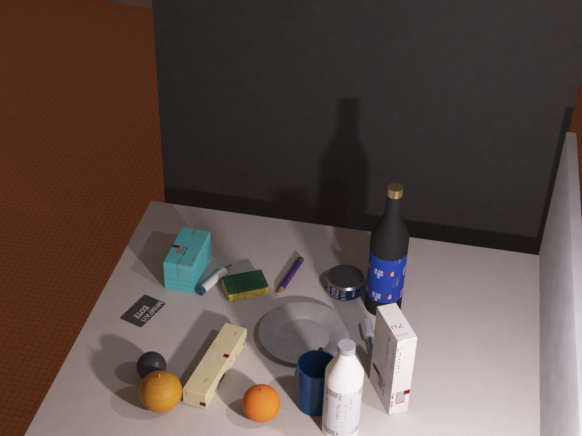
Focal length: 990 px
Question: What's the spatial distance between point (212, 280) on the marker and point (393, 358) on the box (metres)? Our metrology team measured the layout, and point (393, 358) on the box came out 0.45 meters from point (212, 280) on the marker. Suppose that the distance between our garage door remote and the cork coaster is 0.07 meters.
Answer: 0.45

